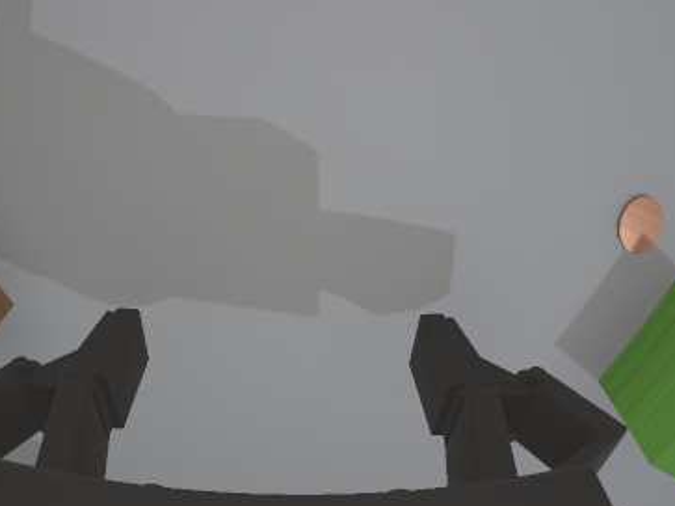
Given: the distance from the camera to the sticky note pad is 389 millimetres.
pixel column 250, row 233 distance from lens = 131 millimetres
